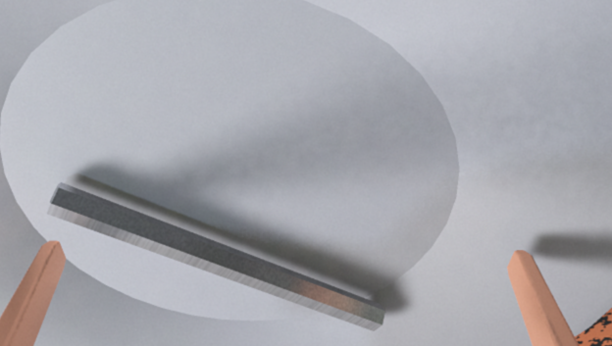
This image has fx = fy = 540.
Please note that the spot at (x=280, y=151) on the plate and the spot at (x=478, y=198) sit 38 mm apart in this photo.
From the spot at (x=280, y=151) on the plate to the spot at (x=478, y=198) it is 38 mm.
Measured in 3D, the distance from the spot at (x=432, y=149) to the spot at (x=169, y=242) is 52 mm.
